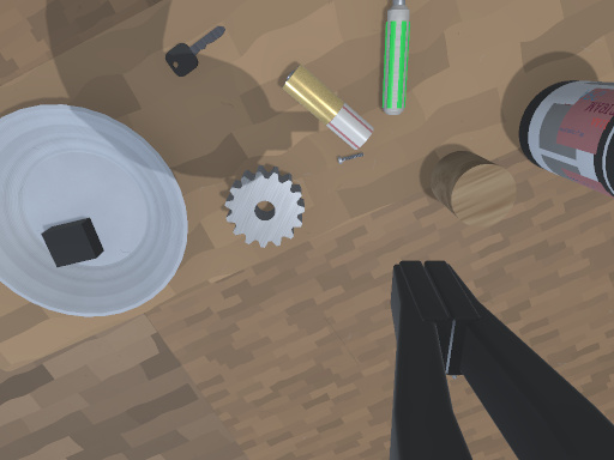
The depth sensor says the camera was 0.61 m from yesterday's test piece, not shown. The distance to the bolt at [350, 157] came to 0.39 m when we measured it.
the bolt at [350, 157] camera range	0.39 m
